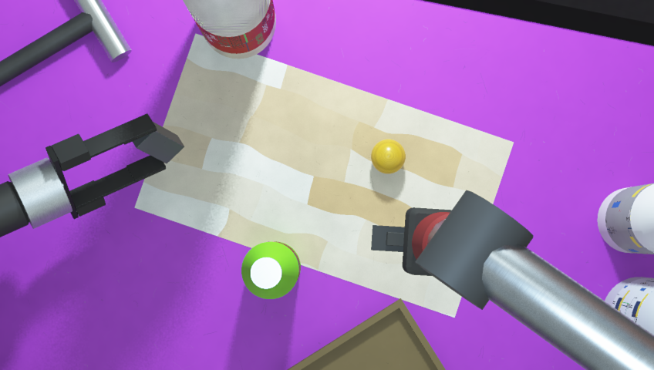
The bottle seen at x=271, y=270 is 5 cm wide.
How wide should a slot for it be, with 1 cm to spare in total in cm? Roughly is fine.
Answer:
6 cm
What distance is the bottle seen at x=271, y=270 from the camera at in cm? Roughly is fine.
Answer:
96 cm
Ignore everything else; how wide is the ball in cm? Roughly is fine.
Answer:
3 cm
